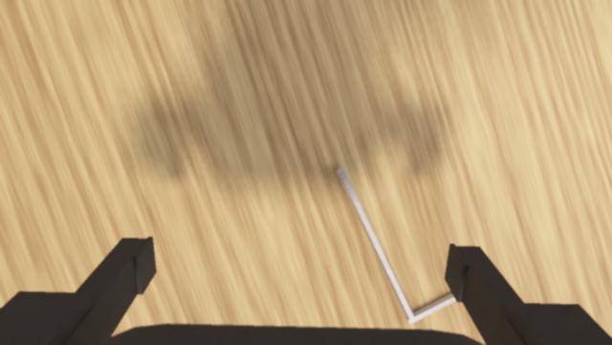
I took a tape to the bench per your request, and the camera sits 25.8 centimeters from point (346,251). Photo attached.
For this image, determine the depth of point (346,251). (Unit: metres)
0.258 metres
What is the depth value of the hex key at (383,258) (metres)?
Approx. 0.255 metres
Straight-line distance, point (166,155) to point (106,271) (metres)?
Approx. 0.104 metres
